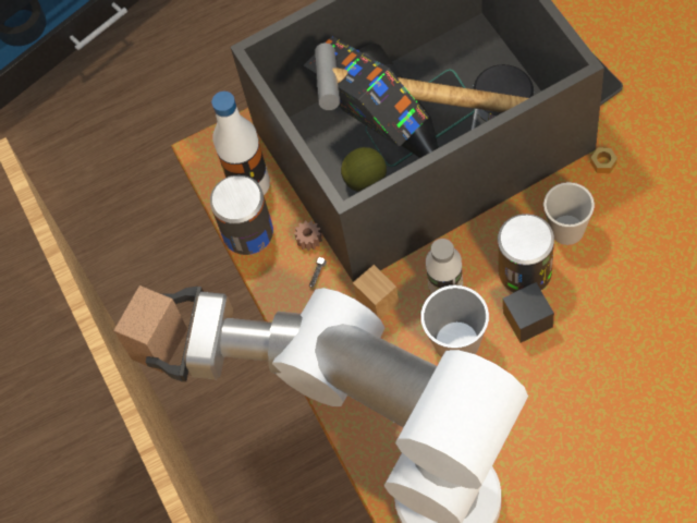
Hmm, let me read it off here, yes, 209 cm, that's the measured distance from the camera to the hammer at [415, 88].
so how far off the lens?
209 cm.
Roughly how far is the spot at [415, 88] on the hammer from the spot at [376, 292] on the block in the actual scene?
Around 28 cm.
